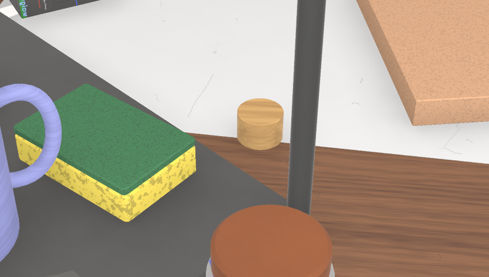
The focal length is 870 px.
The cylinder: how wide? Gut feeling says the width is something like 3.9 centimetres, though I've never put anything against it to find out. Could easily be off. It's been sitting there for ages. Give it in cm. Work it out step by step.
Distance from the camera ≈ 62.2 cm
Edge pixels: (237, 124), (282, 124)
Span in pixels = 282 − 237 = 45 px
Physical span = distance from the camera × span in pixels ÷ focal length = 62.2 × 45 ÷ 870 = 3.2 cm
